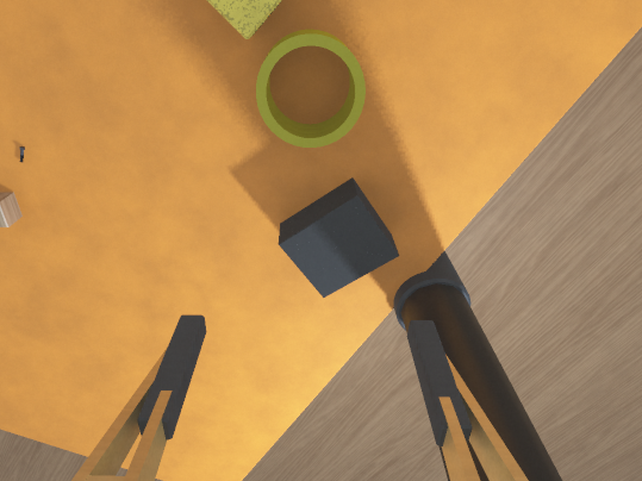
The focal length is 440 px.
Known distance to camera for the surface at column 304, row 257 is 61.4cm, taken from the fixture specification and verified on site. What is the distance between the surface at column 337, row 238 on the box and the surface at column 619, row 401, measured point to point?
222.7cm.

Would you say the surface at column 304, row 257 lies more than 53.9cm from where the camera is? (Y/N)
Y.

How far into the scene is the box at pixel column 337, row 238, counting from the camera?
60.1cm.

